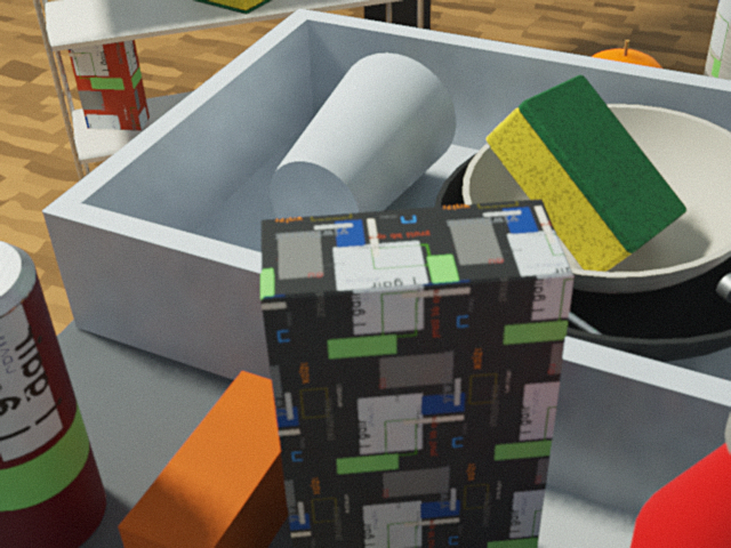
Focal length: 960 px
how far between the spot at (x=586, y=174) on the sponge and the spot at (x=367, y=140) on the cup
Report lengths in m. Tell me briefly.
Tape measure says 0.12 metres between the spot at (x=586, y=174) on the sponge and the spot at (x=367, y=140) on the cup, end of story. 0.12 metres, as you mentioned.
